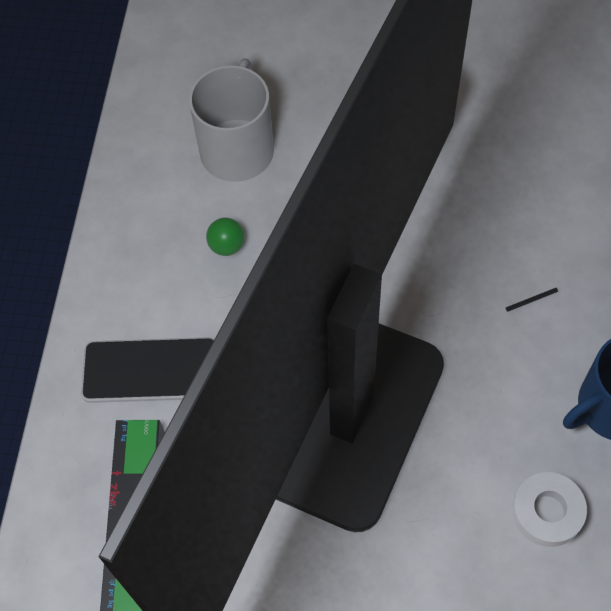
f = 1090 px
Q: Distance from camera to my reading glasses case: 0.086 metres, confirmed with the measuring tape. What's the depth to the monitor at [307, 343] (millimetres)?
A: ~844 millimeters
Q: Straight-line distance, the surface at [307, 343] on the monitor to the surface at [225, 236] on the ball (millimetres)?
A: ~372 millimeters
